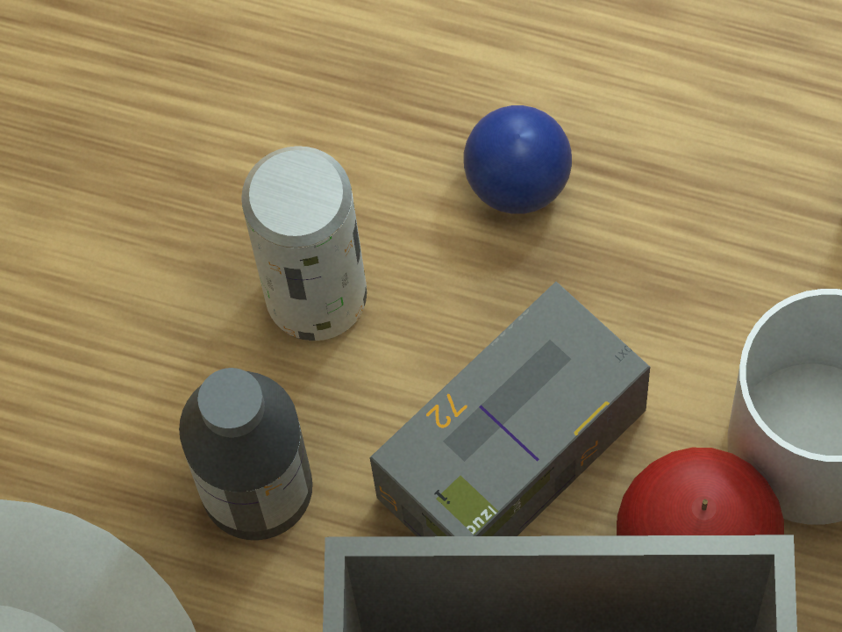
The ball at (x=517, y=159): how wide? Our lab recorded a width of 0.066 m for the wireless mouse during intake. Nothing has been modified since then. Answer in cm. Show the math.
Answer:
Depth ≈ 148.7 cm
Endpoints: (464, 159), (571, 159)
Span in the image = 571 - 464 = 107 px
Focal length ≈ 2870 px
Actual span = depth · span in the image / focal length = 148.7 · 107 / 2870 = 5.5 cm
